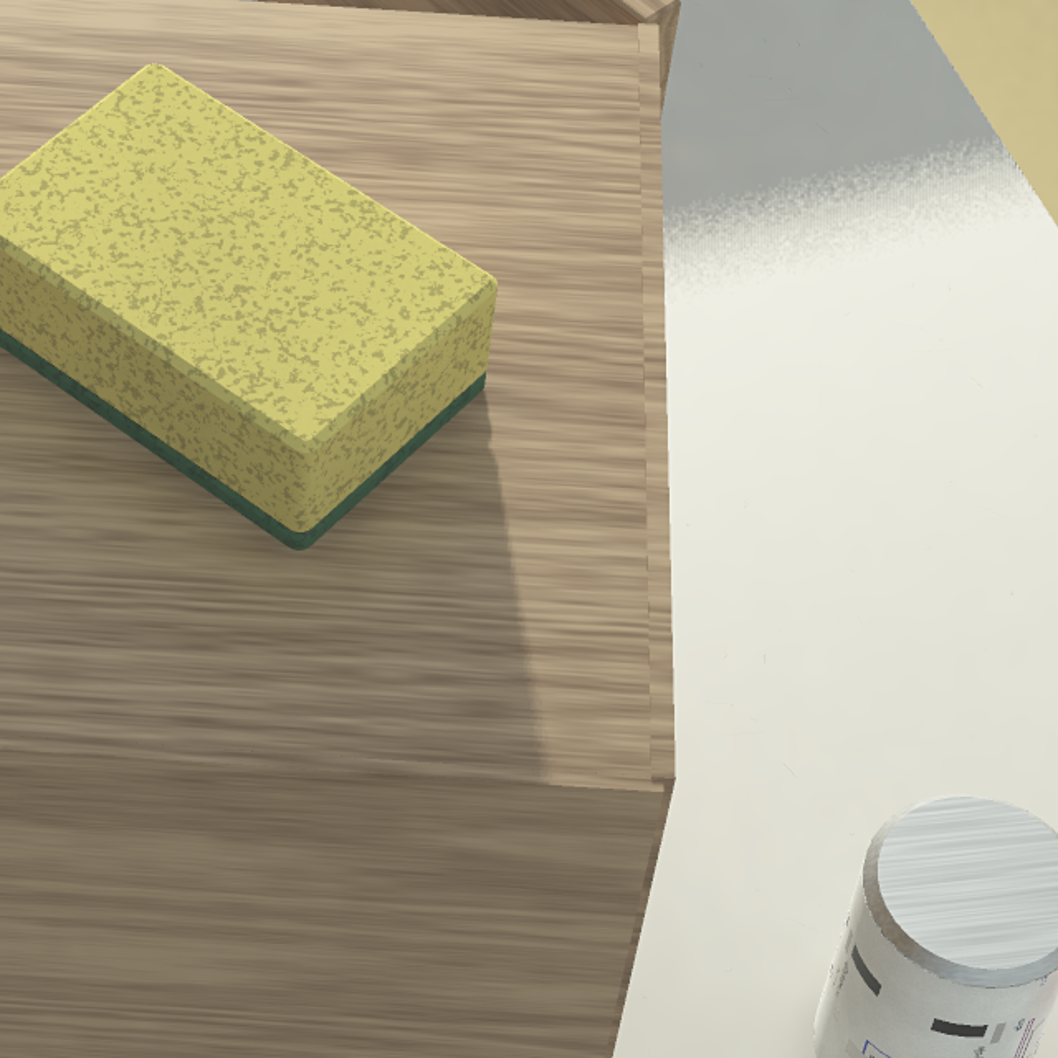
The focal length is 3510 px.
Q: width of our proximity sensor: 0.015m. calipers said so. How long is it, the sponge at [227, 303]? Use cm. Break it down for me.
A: Depth: about 84.9 cm
Edge pixels: (26, 158), (428, 438)
Size in pixels = sqrt((428 - 26)^2 + (438 - 158)^2) = 490 px
Actual size = depth * size in pixels / focal length = 84.9 * 490 / 3510 = 11.9 cm
